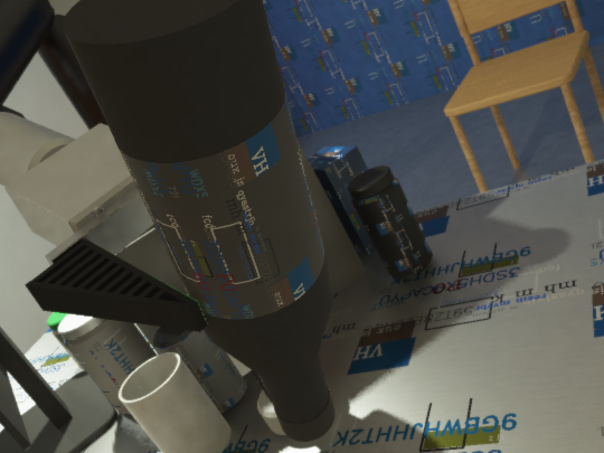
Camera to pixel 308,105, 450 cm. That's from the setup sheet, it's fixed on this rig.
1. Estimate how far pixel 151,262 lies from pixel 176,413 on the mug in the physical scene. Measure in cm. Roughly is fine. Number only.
20
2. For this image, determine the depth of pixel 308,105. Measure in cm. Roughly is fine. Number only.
450
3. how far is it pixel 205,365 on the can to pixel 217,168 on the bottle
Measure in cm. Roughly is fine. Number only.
60
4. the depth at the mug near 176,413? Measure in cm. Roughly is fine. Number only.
71
